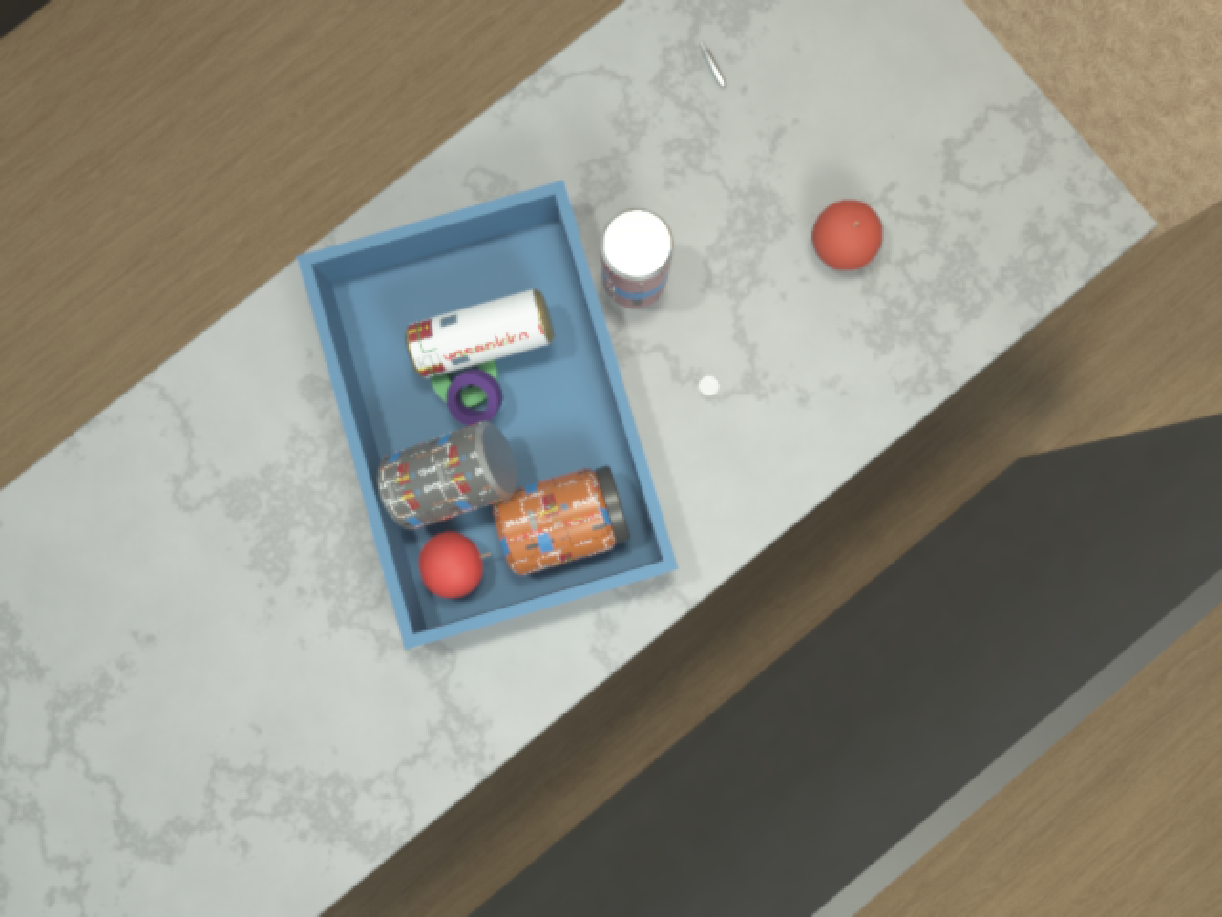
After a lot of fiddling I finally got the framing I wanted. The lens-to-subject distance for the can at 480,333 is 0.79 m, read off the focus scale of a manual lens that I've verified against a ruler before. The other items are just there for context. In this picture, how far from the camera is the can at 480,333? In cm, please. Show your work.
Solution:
Depth = 79.0 cm (from the question)
No estimate is needed, so the answer is 79.0 cm.
